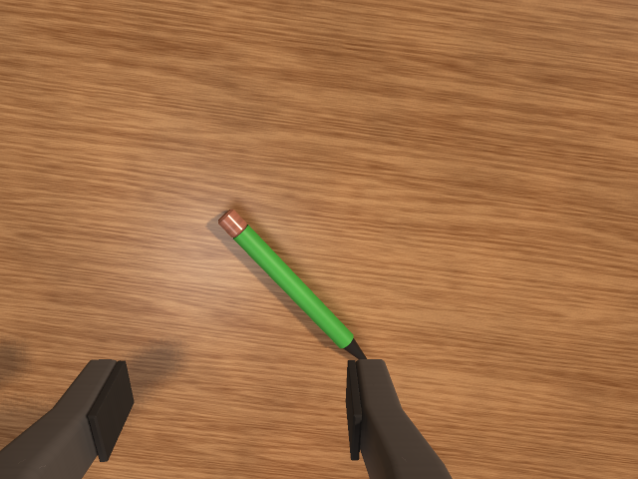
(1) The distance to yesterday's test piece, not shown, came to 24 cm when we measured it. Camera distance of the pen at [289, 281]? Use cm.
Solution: 22.1 cm
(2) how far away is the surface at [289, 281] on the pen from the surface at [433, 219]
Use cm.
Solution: 7.2 cm
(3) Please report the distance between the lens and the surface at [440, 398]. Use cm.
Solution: 25.4 cm
